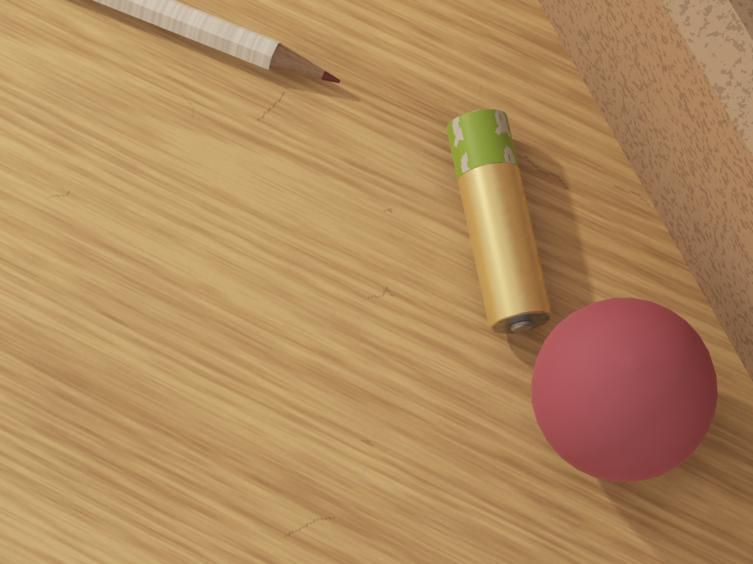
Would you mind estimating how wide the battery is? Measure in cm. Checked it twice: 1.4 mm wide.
I think there's been a mix-up: it looks like 1.4 cm, not 1.4 mm.
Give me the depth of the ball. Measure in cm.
46.5 cm.
